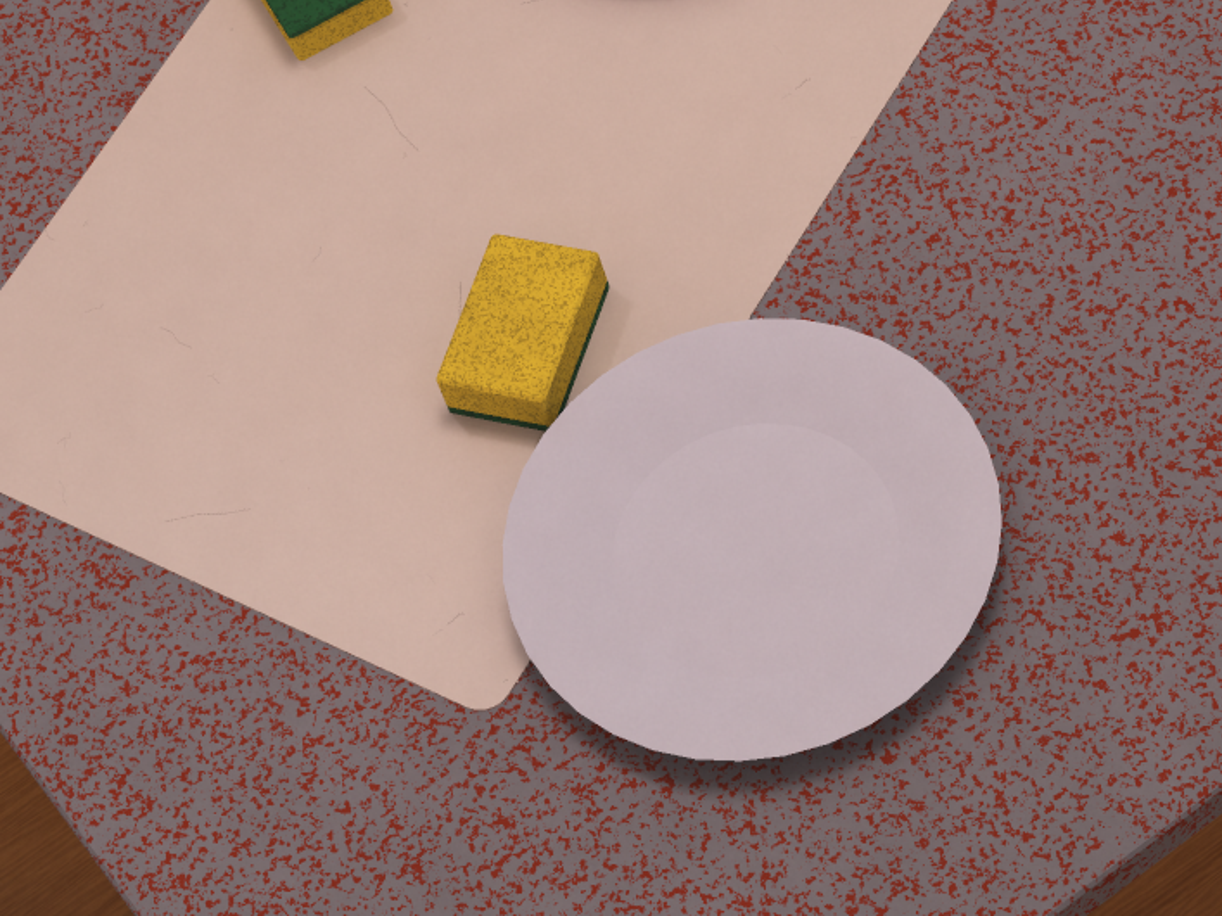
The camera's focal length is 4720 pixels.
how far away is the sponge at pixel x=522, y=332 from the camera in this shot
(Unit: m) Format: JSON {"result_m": 2.57}
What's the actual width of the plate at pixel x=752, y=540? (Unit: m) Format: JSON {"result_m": 0.27}
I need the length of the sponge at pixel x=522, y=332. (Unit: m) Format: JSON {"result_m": 0.1}
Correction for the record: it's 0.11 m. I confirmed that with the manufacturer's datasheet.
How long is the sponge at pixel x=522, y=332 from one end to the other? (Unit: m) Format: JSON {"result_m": 0.11}
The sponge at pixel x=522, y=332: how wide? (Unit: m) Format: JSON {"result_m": 0.07}
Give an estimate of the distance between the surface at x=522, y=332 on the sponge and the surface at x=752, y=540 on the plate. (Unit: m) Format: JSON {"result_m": 0.19}
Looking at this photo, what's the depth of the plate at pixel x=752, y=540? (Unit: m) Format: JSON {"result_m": 2.69}
